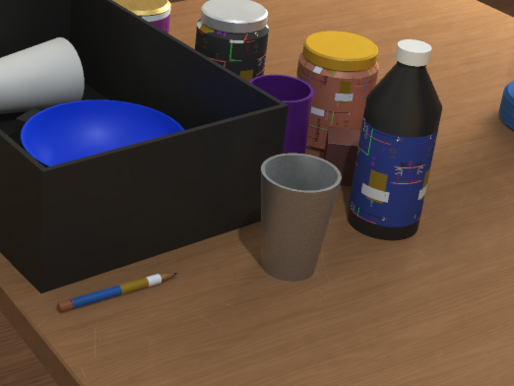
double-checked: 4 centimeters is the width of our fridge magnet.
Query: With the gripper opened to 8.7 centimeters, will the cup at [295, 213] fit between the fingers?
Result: yes
